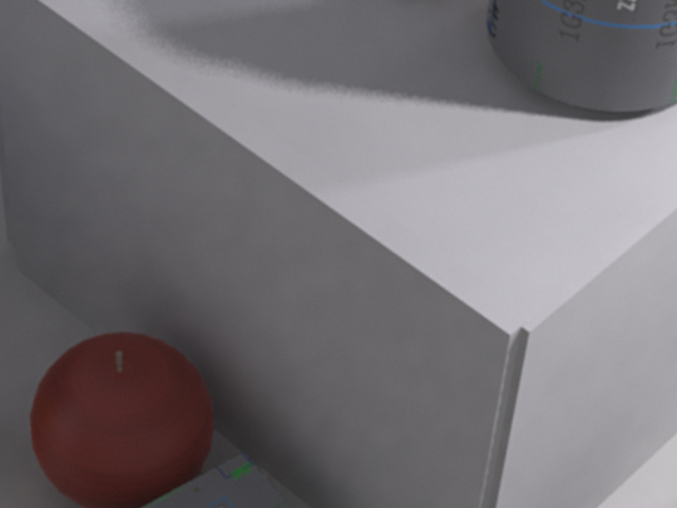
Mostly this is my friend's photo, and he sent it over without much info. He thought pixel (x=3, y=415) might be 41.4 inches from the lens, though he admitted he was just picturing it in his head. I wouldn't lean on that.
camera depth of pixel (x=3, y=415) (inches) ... 33.6
